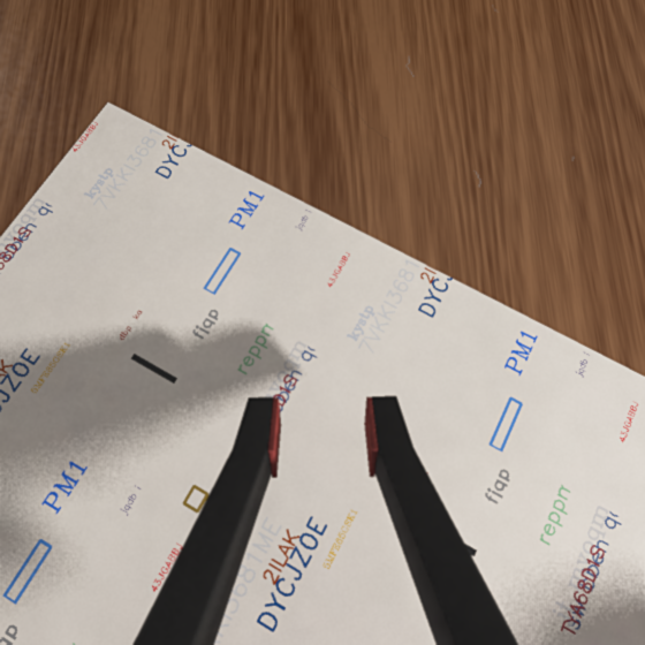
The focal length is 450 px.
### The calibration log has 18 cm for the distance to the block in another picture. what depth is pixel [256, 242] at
17.2 cm

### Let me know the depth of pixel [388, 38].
19.7 cm

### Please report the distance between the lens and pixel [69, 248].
17 cm

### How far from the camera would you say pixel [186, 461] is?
15.2 cm

